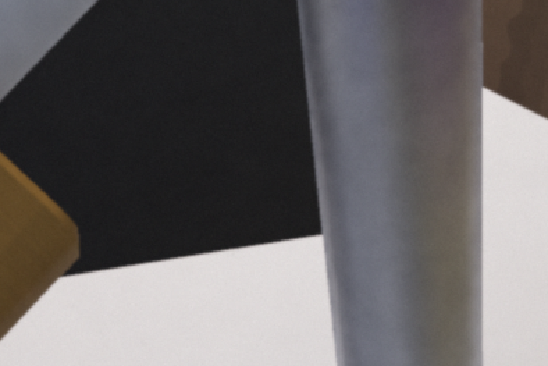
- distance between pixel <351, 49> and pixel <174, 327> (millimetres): 465
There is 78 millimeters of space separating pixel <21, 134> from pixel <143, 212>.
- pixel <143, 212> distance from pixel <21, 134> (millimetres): 78
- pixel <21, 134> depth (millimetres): 713
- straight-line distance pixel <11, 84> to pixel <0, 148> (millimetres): 264
